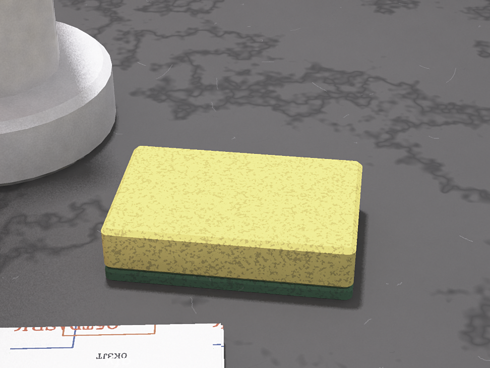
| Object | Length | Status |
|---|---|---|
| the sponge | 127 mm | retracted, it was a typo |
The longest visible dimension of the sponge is 103 mm.
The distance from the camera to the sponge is 421 mm.
